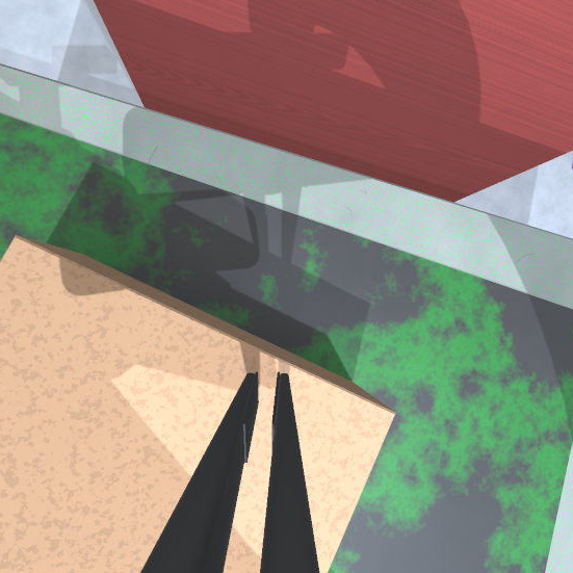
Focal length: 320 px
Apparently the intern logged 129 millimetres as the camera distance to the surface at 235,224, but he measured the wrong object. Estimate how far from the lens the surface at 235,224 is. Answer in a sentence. I'd estimate 179 millimetres.
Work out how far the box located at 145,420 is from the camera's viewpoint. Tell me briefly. Looks like 120 millimetres.
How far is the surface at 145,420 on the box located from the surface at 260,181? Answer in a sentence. It's about 133 millimetres.
